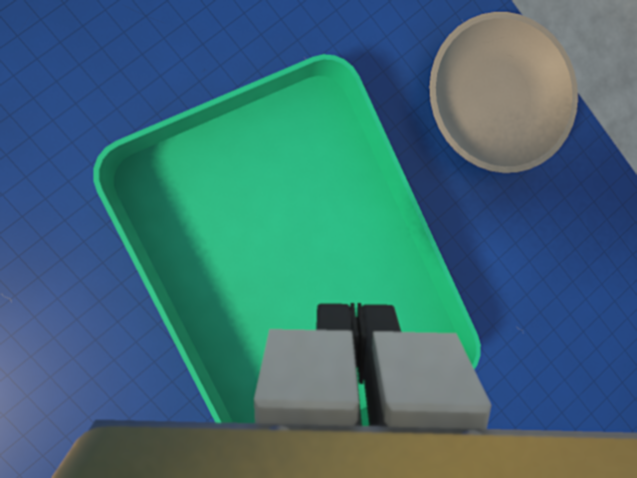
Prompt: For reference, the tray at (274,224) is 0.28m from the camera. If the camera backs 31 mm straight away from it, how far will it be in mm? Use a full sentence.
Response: That comes to 311 mm.

